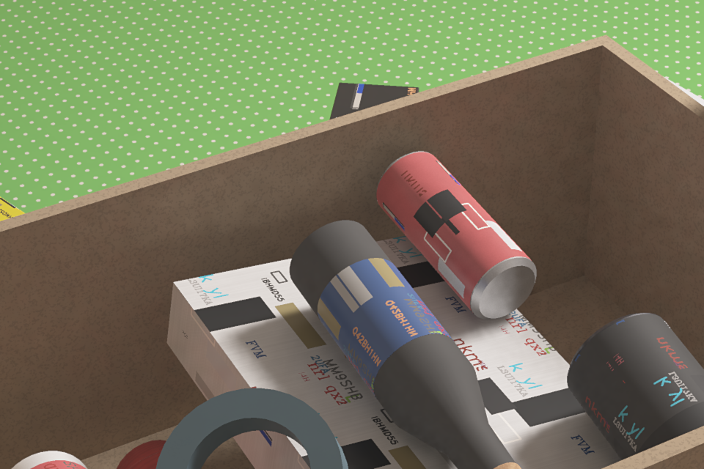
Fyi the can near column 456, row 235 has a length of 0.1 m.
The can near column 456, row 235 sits 0.9 m from the camera.
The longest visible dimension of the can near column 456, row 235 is 0.1 m.
